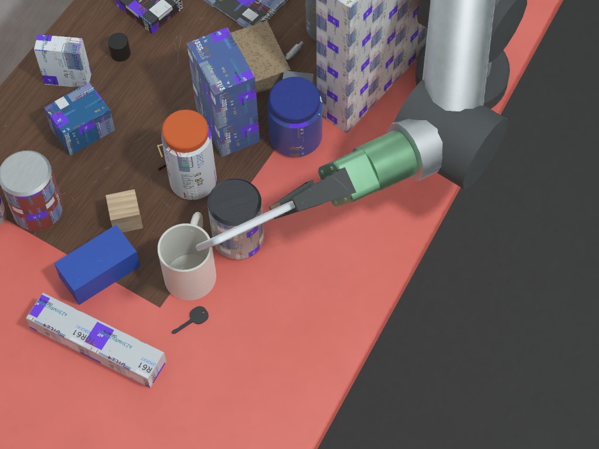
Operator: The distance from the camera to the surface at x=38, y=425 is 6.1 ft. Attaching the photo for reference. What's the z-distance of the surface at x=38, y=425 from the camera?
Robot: 6.1 ft
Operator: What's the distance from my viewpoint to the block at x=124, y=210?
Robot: 6.4 ft
